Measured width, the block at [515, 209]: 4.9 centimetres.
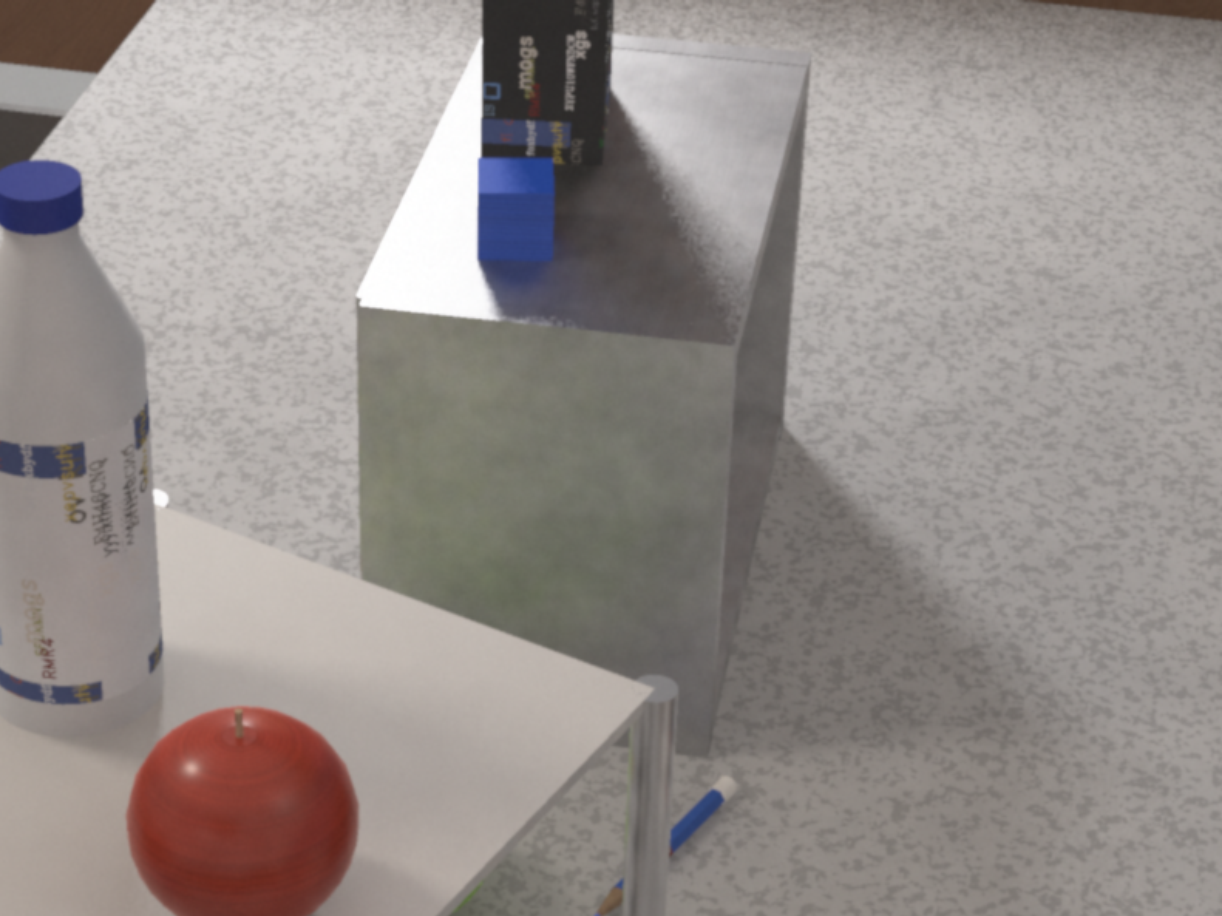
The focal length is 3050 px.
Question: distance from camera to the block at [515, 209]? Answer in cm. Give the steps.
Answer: Real size = 4.9 cm (from the question)
Opposite edges: (478, 209), (553, 209)
Size in pixels = 553 − 478 = 75 px
Distance = focal length × real size ÷ size in pixels = 3050 × 4.9 ÷ 75 = 199.3 cm
